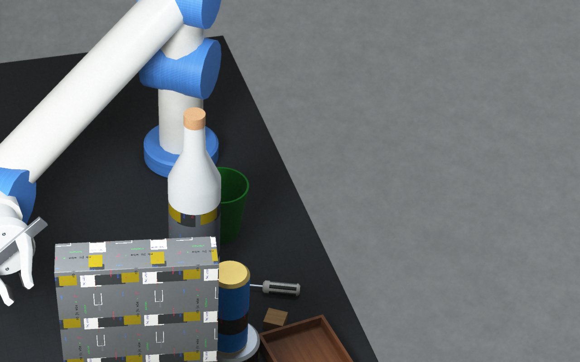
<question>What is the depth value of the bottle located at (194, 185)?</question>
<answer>Roughly 1.66 metres</answer>
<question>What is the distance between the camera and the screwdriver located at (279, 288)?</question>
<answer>Roughly 1.77 metres</answer>
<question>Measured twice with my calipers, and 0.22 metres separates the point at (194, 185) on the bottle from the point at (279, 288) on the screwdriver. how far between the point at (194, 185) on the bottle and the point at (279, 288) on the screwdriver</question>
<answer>0.22 metres</answer>
